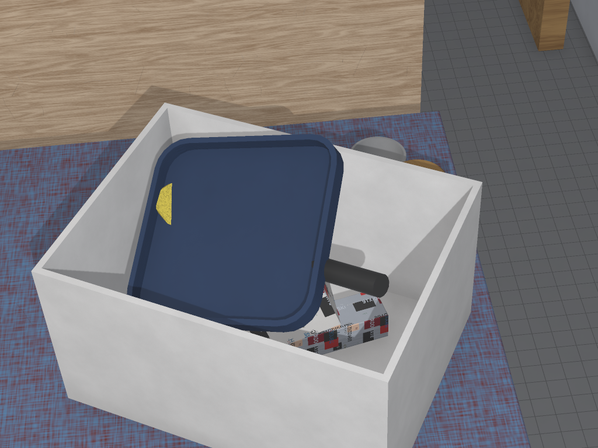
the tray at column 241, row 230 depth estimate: 132 centimetres
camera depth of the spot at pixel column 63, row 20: 184 centimetres
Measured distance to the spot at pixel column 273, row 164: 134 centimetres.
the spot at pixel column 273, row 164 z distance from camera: 134 centimetres
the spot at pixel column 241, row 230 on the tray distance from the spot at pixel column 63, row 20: 68 centimetres
